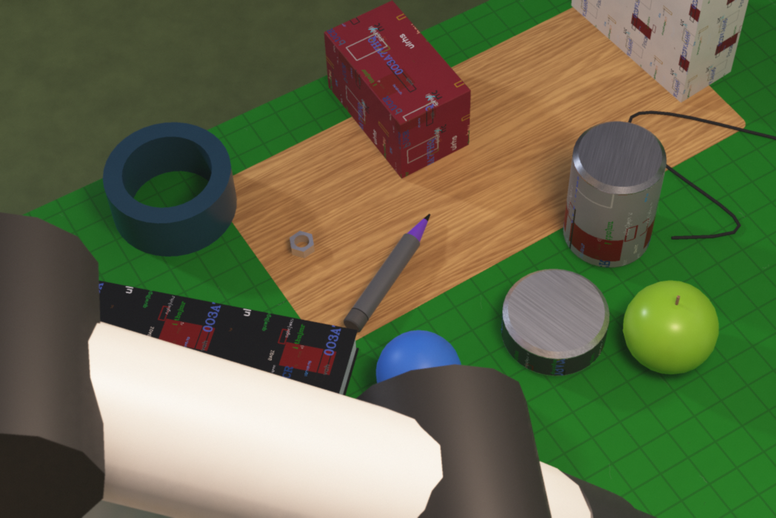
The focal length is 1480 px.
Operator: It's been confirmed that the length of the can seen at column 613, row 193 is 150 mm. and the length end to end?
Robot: 150 mm
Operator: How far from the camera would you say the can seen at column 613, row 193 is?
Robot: approx. 1385 mm
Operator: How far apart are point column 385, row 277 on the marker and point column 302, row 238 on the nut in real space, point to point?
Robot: approx. 104 mm
